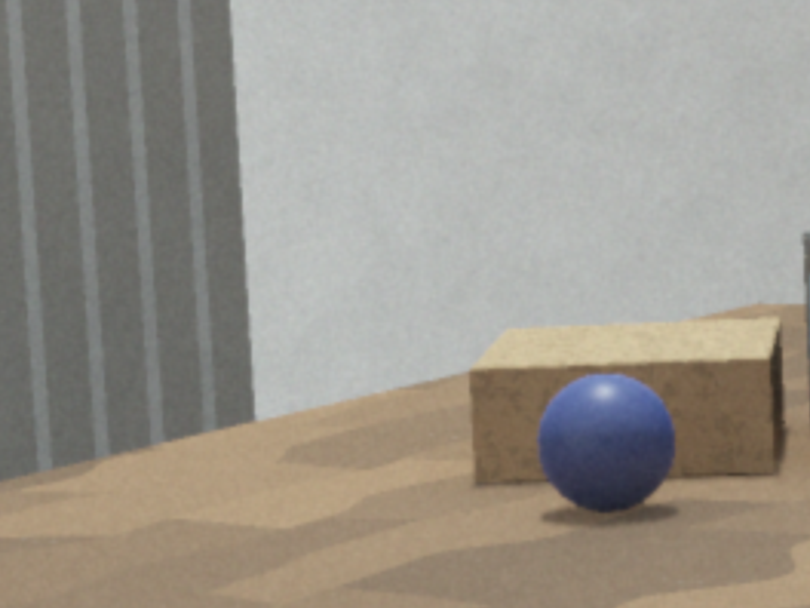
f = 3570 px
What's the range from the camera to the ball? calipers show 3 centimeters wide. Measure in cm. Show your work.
True size ≈ 3.0 cm (your figure)
Edges: (538, 443), (673, 443)
Size in the image = 673 - 538 = 135 px
Distance = focal length × true size / size in the image = 3570 × 3.0 / 135 = 79.3 cm
